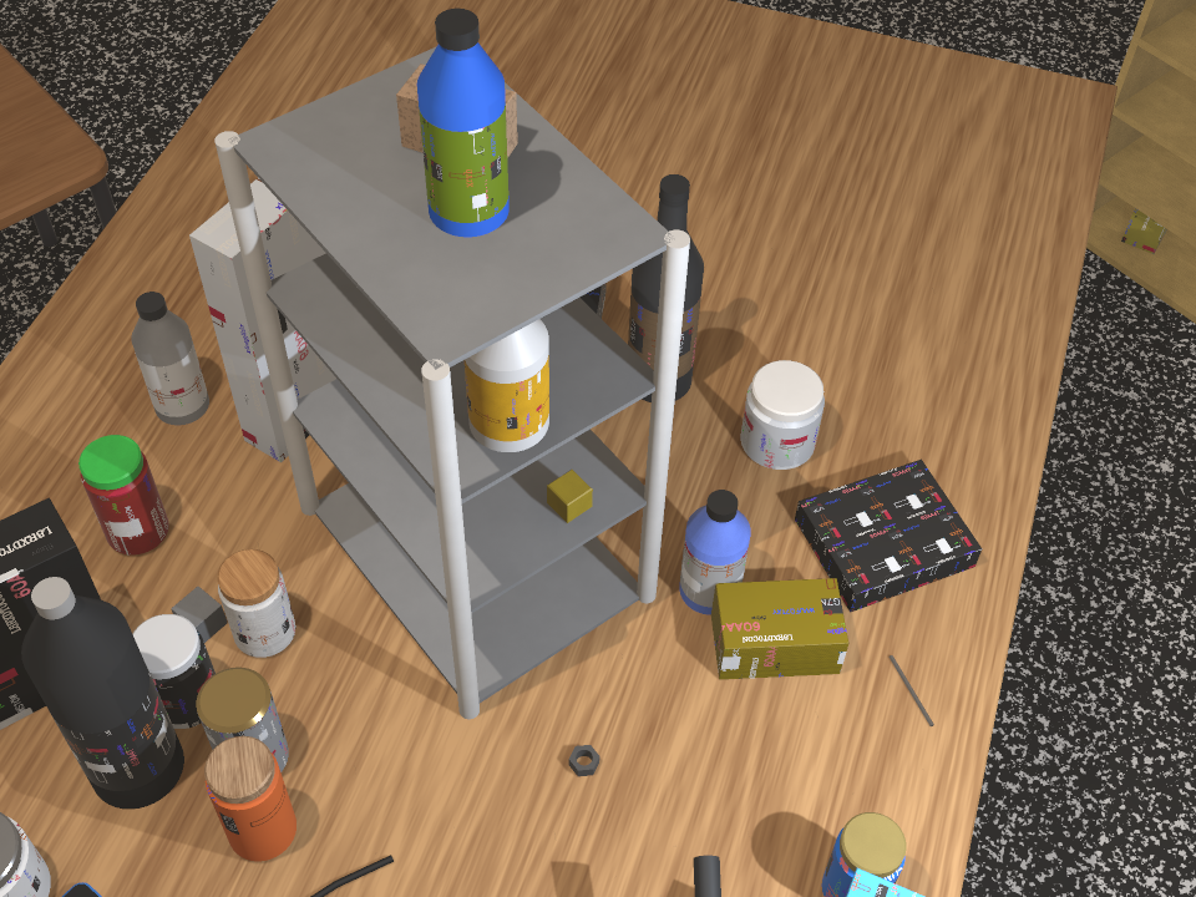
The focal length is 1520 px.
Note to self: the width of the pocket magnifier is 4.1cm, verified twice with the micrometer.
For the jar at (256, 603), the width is 5.9cm.
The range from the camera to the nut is 144.2cm.
